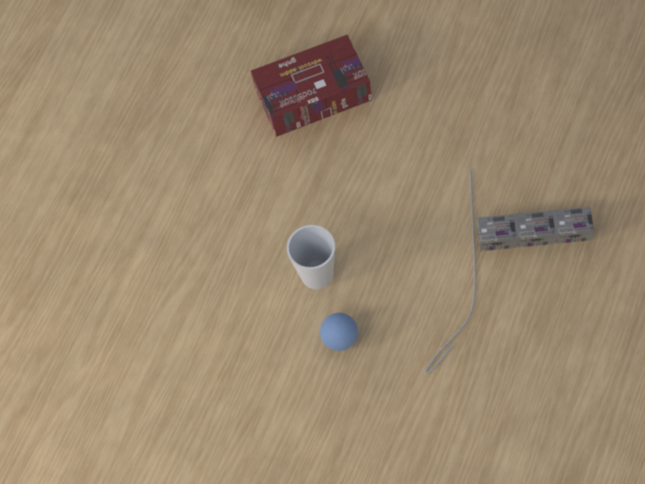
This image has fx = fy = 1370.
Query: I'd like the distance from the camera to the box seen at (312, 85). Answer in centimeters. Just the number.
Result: 215
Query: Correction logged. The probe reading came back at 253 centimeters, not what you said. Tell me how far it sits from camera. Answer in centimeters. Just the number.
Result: 253
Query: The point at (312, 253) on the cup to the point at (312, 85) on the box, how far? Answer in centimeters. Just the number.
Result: 32
